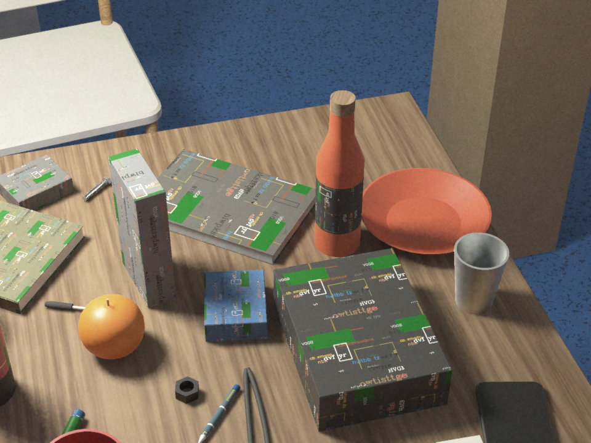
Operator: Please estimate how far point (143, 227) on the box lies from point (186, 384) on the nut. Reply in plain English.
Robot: Looks like 19 centimeters.
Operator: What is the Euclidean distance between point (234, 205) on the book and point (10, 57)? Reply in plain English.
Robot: roughly 125 centimeters
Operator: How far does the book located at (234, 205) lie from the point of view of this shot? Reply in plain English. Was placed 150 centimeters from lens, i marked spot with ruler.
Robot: 150 centimeters, as you mentioned.
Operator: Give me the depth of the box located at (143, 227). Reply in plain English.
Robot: That's 129 centimeters.
